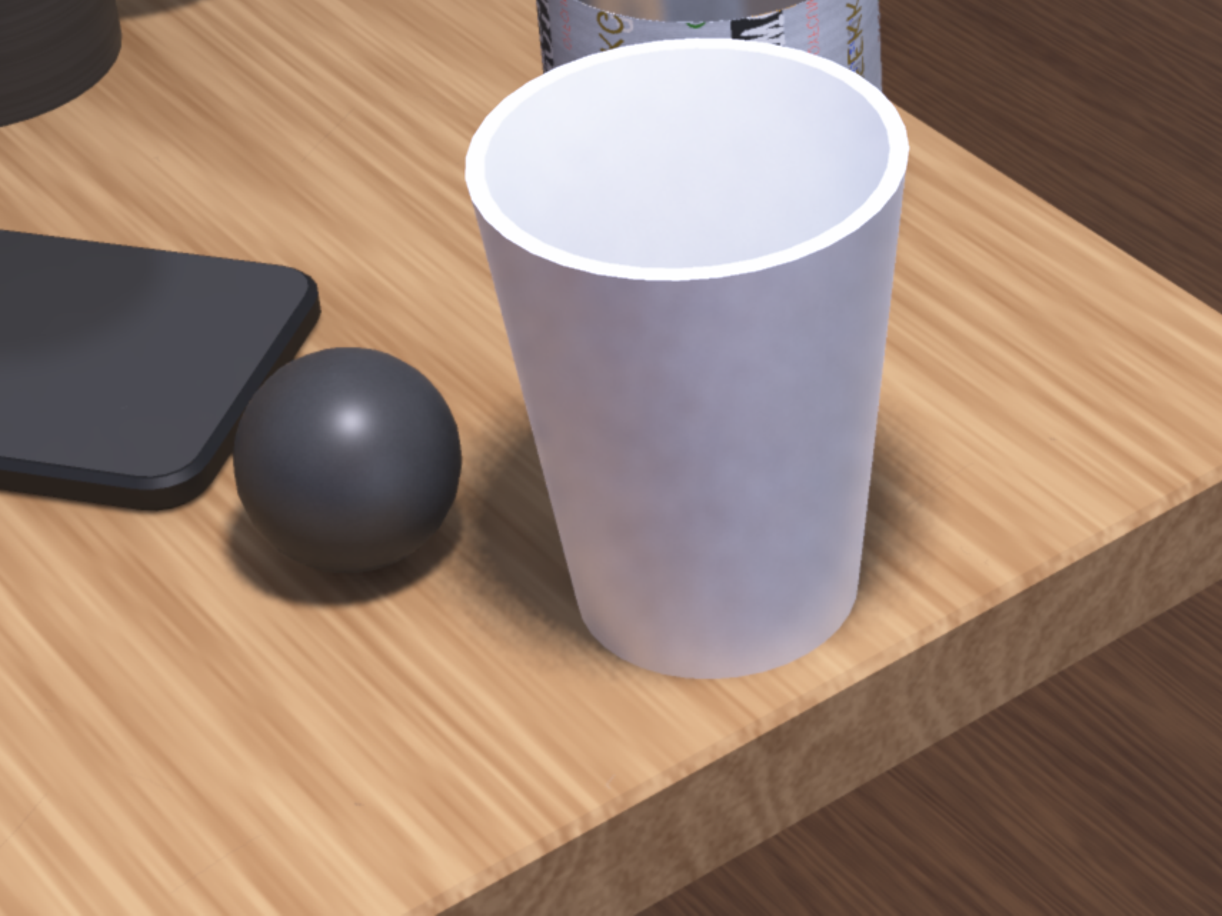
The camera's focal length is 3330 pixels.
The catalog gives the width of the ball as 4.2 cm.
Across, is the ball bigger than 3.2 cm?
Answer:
yes
